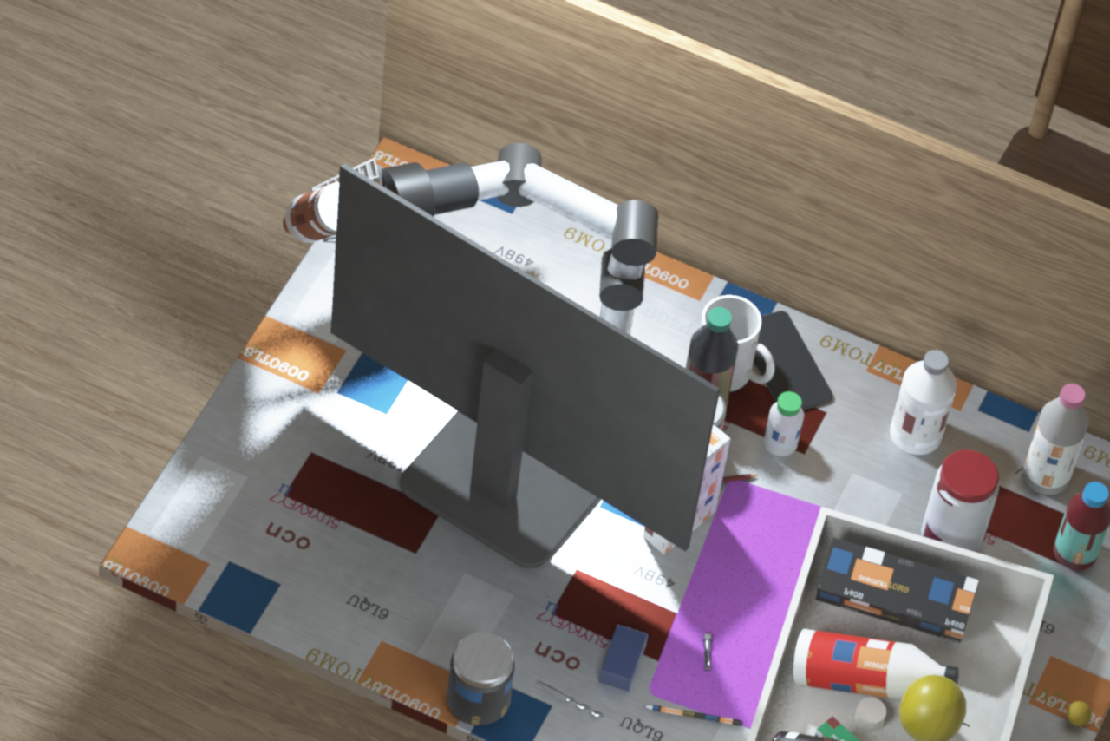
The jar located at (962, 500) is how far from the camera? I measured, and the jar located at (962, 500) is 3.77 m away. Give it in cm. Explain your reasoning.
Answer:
Distance from the camera: about 377.0 cm (your figure)
So the depth is 377.0 cm.
